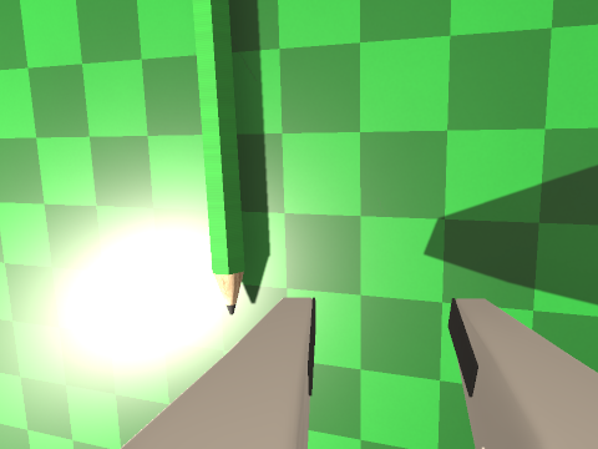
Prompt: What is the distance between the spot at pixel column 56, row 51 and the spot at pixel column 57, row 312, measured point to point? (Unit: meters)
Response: 0.086 metres

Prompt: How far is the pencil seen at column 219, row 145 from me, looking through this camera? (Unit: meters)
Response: 0.125 metres

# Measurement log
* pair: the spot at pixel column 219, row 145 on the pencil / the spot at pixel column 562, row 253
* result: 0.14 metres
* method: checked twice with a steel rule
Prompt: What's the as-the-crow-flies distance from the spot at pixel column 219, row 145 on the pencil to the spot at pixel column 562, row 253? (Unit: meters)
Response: 0.14 metres

